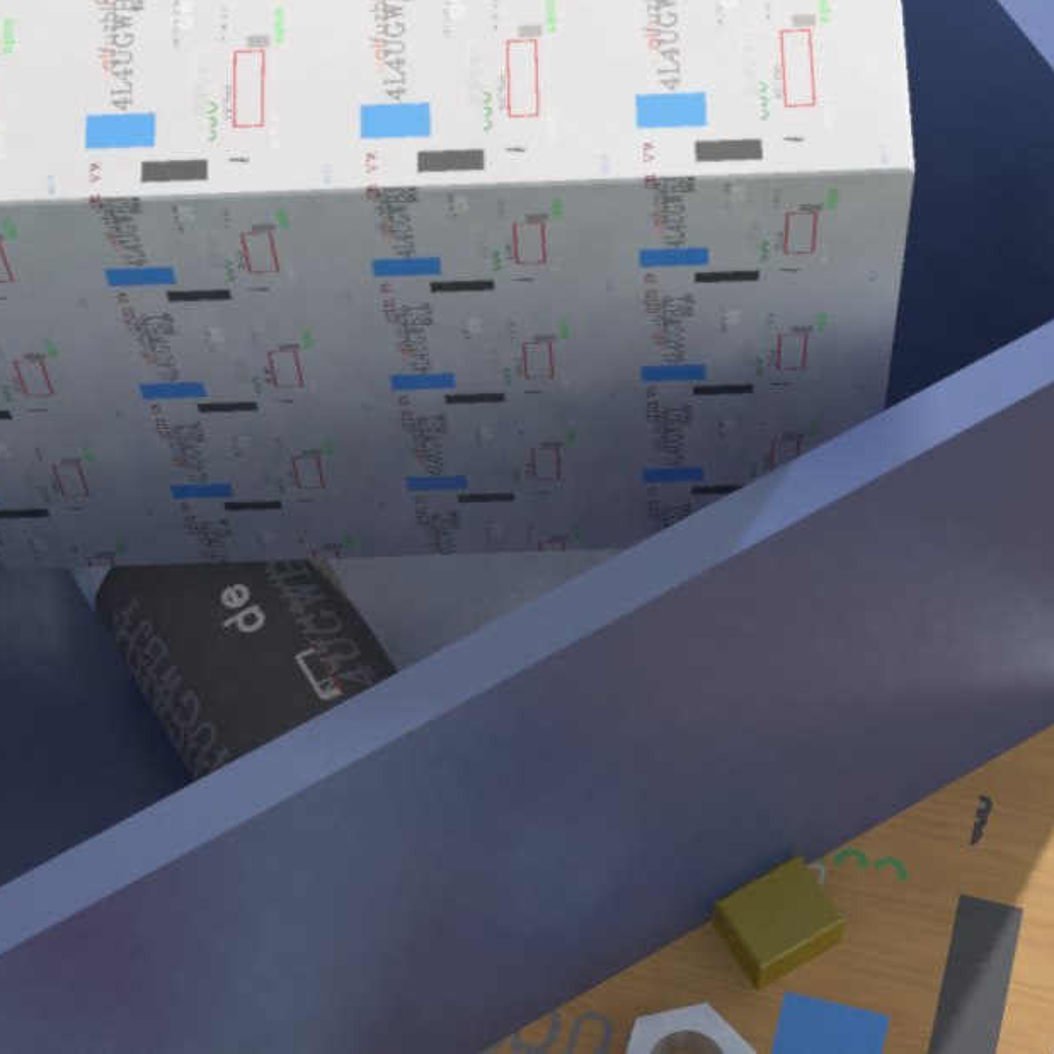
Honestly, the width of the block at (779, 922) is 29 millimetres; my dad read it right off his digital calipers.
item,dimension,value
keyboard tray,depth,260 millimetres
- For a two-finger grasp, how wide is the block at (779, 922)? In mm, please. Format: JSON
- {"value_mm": 29}
